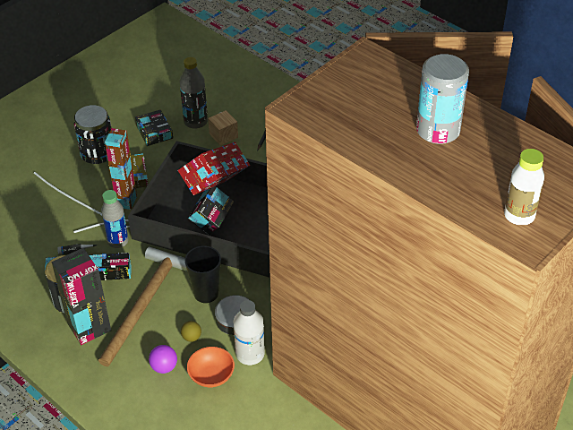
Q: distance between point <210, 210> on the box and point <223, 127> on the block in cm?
29
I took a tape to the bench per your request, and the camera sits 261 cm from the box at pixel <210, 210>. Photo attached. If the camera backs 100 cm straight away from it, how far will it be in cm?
361
